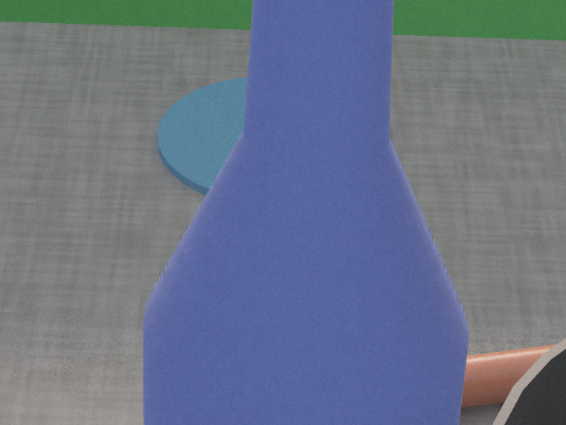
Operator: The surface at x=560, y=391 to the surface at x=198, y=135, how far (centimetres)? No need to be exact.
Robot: 32
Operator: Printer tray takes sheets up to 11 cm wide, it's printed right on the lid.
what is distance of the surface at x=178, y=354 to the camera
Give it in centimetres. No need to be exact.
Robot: 42
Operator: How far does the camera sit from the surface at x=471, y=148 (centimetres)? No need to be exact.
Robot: 85
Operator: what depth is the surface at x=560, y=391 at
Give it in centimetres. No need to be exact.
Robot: 56
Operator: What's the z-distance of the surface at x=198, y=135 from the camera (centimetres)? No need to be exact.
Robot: 85
